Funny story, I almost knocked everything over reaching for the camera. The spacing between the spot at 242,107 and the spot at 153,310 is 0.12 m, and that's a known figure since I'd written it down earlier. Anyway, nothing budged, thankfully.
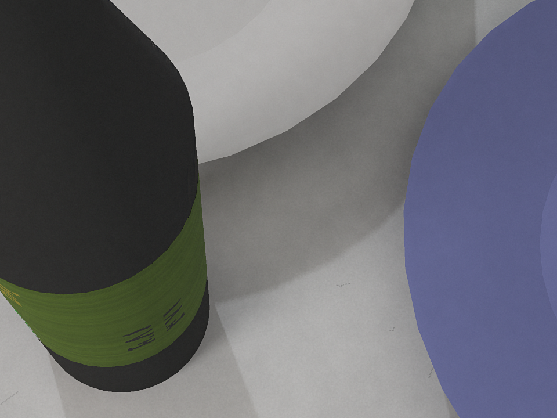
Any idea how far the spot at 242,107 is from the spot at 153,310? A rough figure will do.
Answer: 0.12 m
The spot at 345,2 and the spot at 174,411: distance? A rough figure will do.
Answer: approximately 0.17 m
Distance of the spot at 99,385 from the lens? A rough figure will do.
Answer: approximately 0.31 m
